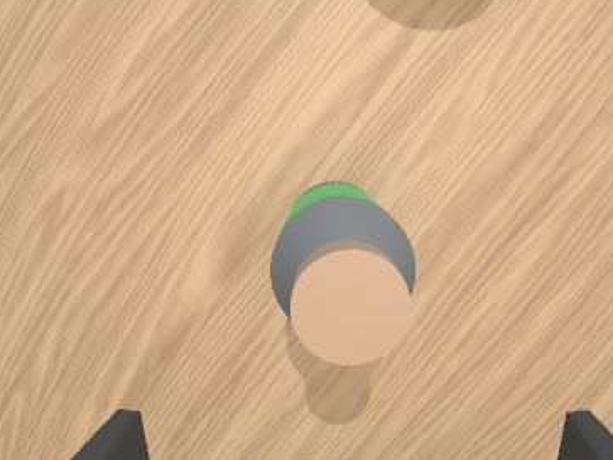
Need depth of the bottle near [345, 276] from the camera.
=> about 13 centimetres
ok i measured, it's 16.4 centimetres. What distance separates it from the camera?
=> 16.4 centimetres
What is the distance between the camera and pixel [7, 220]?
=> about 33.4 centimetres
